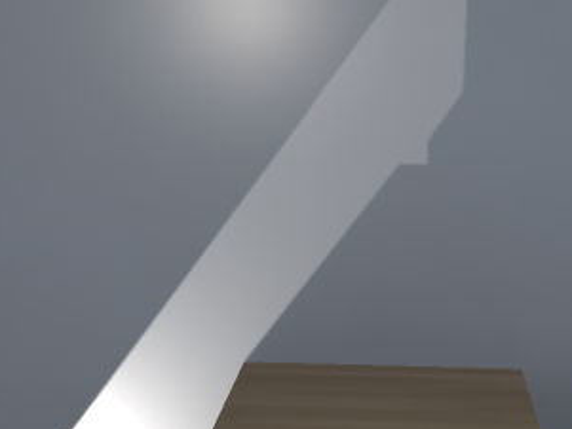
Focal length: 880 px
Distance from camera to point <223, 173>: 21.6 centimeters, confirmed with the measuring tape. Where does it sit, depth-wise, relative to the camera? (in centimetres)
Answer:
21.6 centimeters, going by the figure you gave.
